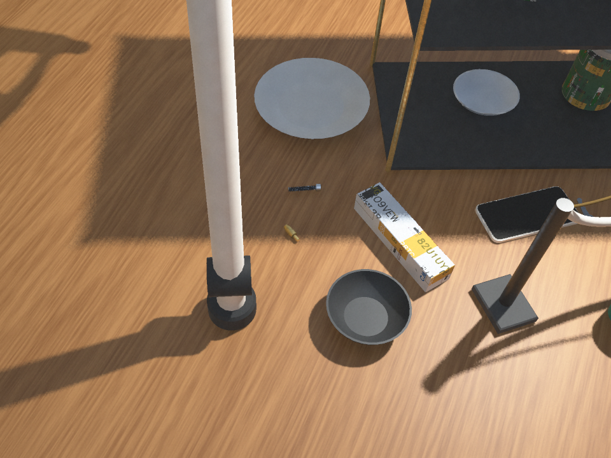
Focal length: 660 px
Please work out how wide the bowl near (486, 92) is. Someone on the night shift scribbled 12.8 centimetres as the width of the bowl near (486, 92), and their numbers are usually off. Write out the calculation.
Distance from the camera ~ 116.6 cm
Edge pixels: (454, 92), (519, 92)
Size in pixels = 519 - 454 = 65 px
Physical size = distance from the camera * size in pixels / focal length = 116.6 * 65 / 660 = 11.5 cm
